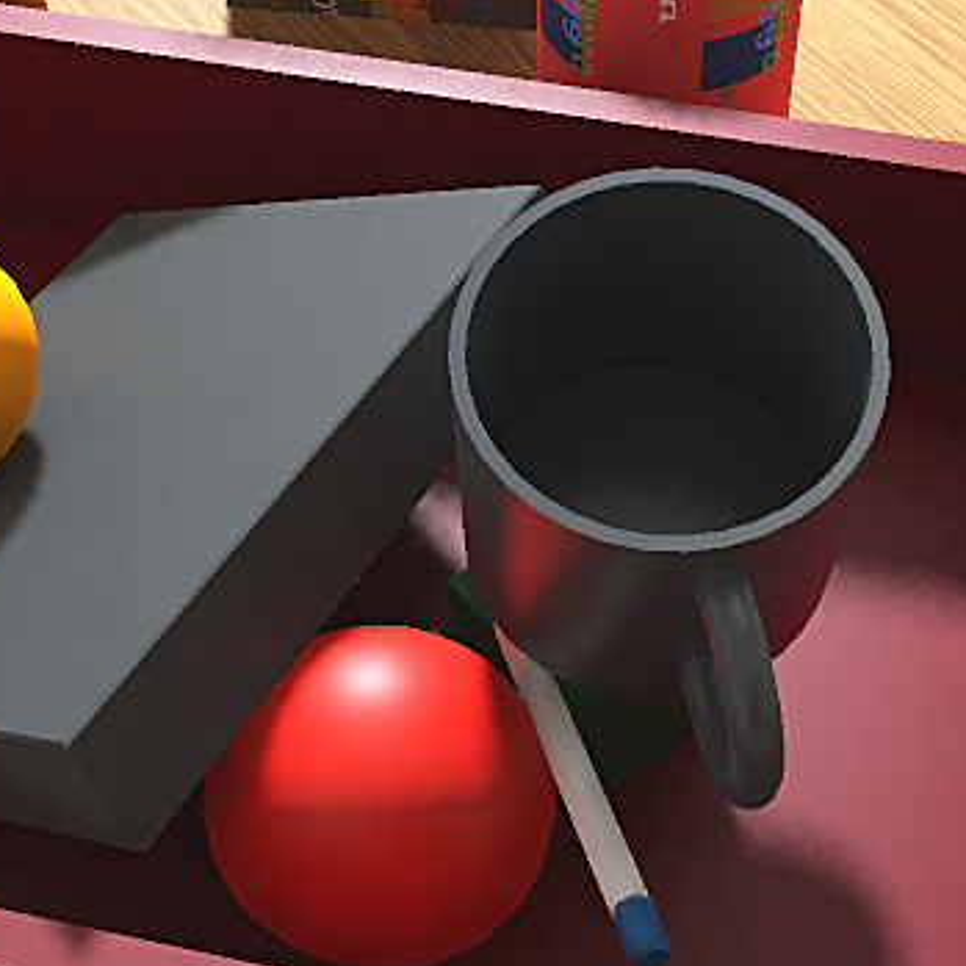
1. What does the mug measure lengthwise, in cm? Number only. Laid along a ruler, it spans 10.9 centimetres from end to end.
10.9
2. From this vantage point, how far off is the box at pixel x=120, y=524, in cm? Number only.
41.2
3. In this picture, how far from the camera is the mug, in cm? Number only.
44.4
